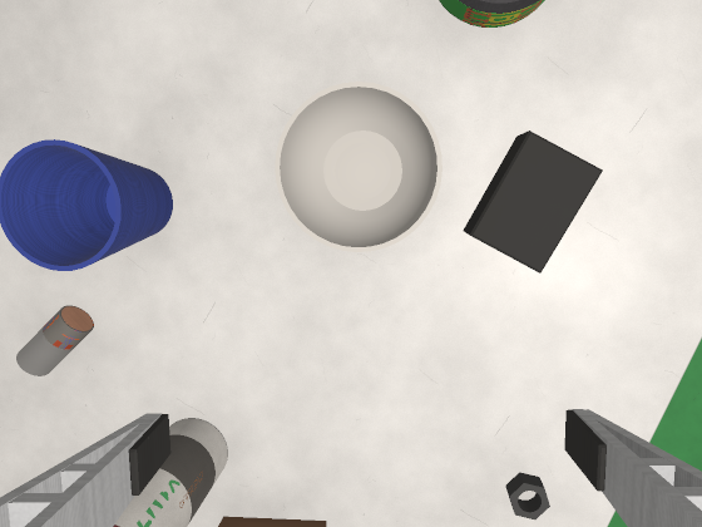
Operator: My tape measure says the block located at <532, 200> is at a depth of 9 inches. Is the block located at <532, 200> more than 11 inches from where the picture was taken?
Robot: no
